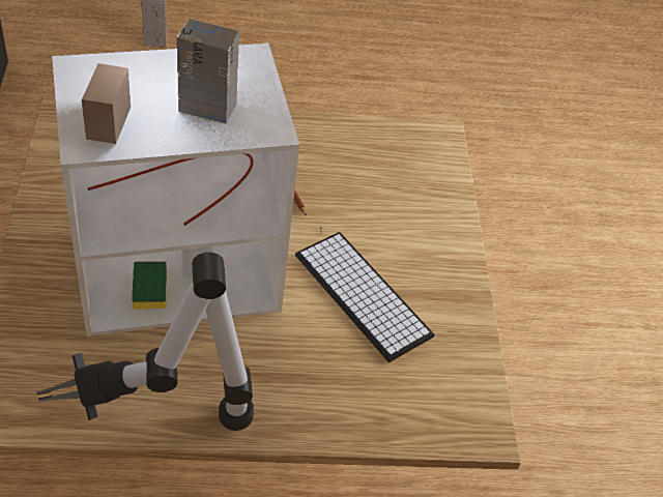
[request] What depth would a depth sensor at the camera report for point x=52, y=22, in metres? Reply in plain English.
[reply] Point x=52, y=22 is at a depth of 3.76 metres.
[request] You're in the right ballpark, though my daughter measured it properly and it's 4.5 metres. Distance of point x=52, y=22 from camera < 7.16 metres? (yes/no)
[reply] yes
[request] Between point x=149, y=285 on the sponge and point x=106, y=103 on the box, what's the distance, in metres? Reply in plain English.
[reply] In the real scene, point x=149, y=285 on the sponge and point x=106, y=103 on the box are separated by 0.67 metres, point to point.
